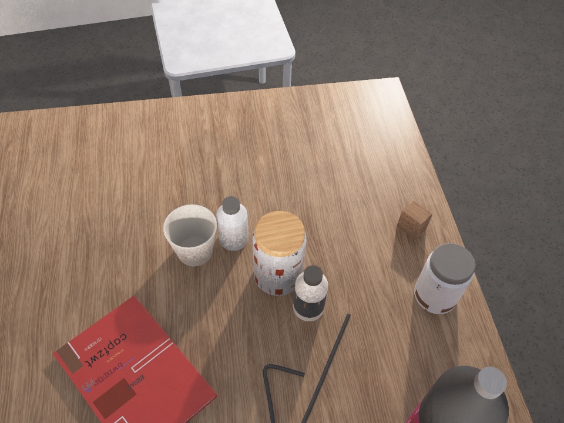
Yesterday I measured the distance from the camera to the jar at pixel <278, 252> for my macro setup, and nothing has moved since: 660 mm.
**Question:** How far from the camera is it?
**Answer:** 660 mm

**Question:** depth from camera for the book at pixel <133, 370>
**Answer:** About 679 mm

